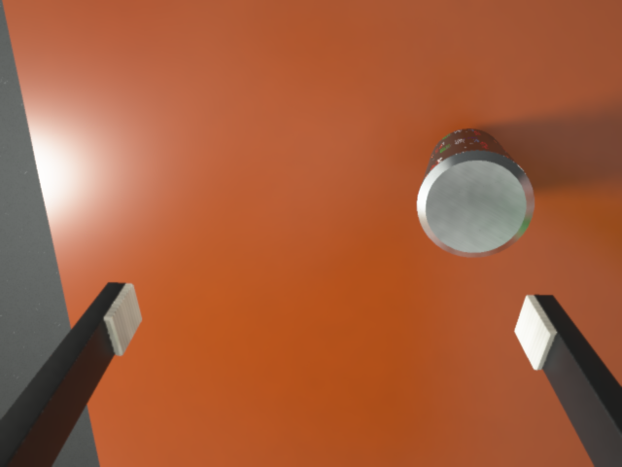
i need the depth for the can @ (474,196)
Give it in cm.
Around 20.6cm
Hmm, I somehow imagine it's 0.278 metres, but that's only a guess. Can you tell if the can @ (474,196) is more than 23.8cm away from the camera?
No
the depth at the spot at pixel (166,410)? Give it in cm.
Around 50.4cm
